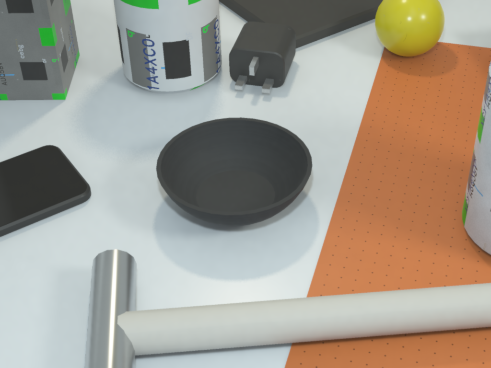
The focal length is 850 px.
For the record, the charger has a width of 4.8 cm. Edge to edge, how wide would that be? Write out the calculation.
Actual span = 4.8 cm (given)
Answer: 4.8 cm
